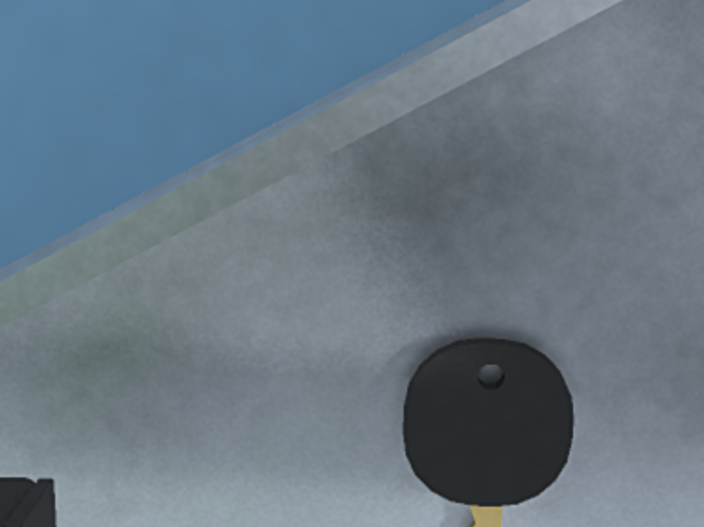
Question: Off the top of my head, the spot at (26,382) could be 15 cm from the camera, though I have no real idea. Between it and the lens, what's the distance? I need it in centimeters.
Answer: I'd say 19.7 cm.

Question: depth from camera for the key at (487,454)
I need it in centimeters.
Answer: Somewhere near 19.3 cm.

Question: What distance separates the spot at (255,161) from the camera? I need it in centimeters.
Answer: Roughly 12.3 cm.

